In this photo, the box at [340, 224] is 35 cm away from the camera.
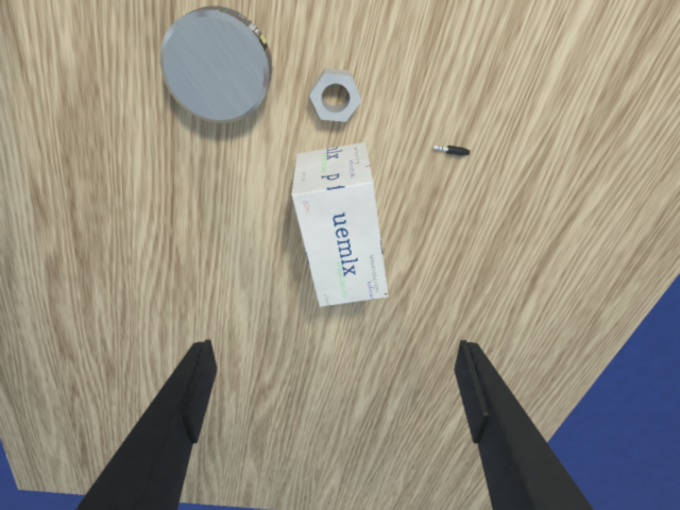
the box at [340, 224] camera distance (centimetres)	35
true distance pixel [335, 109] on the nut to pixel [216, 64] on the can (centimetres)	9.6
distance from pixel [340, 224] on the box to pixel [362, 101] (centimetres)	10.9
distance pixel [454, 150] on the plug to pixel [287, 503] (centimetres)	62.6
